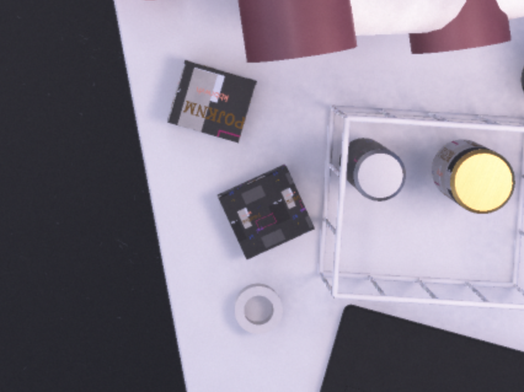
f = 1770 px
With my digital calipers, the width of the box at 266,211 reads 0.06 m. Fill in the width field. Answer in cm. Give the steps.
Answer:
Real size = 6.0 cm, as given
No estimate is needed, so the answer is 6.0 cm.
